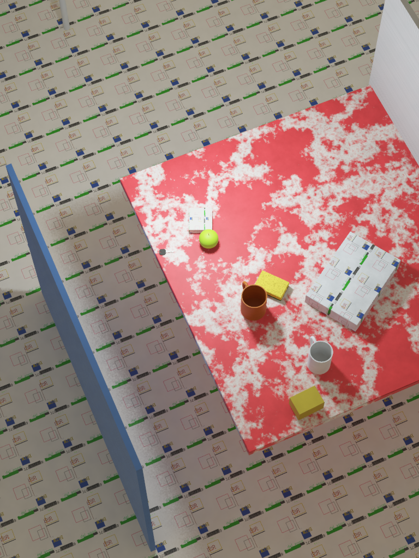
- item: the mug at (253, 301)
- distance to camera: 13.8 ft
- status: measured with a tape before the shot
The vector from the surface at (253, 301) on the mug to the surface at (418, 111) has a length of 2.8 ft.
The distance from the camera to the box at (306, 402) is 13.1 ft.
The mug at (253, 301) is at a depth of 13.8 ft.
